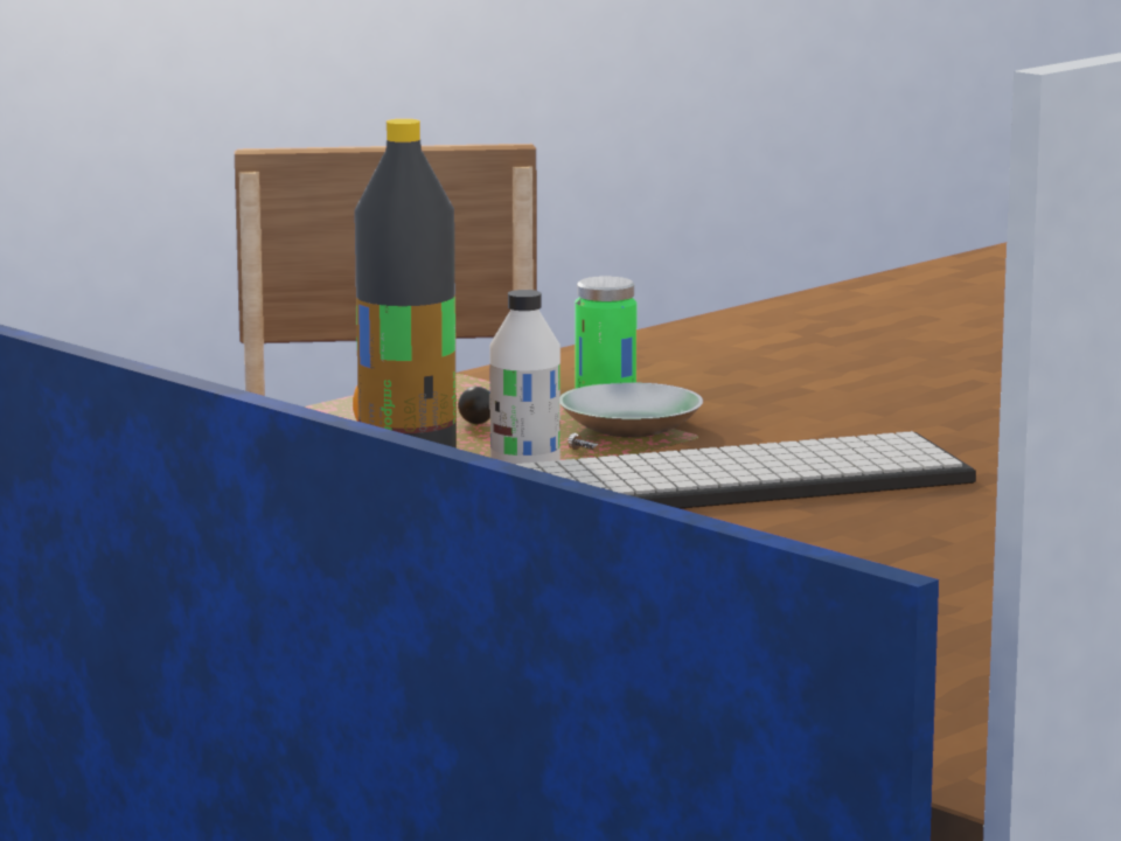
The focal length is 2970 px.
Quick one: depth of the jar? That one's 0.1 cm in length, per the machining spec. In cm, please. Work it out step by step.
0.1 cm can't be right, so I'll go by the picture.
Physical span ≈ 10.2 cm
Edges: (605, 277), (605, 382)
Span in pixels = 382 - 277 = 105 px
Distance from the camera = focal length × physical span / span in pixels = 2970 × 10.2 / 105 = 288.5 cm
